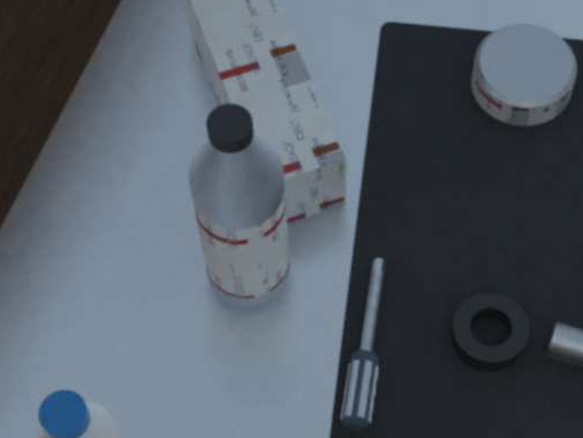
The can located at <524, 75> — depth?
103.9 cm
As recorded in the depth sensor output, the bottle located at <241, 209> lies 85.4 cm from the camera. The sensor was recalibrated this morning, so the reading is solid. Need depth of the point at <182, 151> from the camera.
105.4 cm
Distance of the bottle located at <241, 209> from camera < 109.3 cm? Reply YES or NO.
YES
